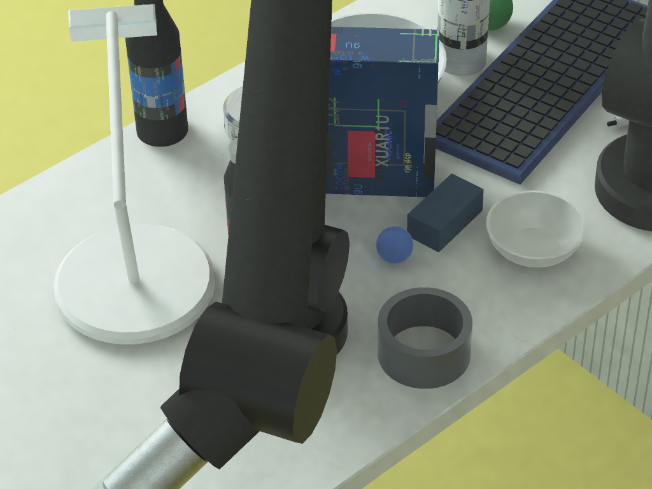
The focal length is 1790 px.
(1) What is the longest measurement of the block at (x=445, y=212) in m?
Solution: about 0.09 metres
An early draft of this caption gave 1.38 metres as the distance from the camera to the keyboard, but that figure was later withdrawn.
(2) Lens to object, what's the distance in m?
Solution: about 2.09 metres
